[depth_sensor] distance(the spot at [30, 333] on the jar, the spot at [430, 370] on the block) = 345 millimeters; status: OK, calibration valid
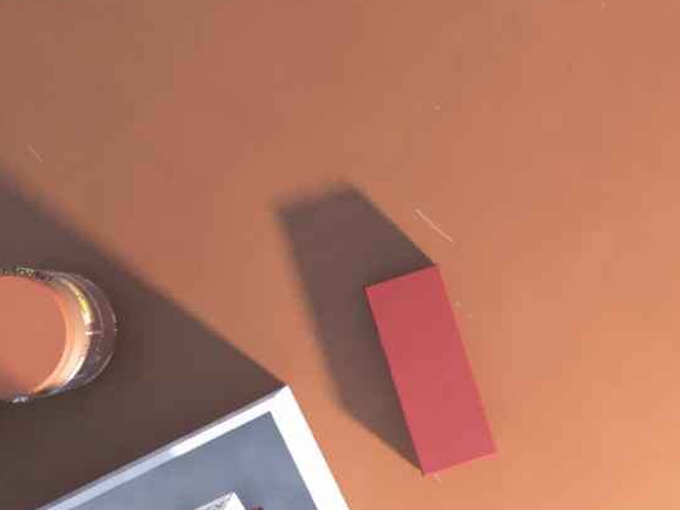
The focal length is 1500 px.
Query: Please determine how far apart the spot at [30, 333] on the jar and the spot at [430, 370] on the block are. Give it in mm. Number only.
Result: 345
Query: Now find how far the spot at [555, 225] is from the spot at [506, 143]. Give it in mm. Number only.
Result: 85
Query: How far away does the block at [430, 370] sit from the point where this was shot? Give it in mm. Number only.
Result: 1292
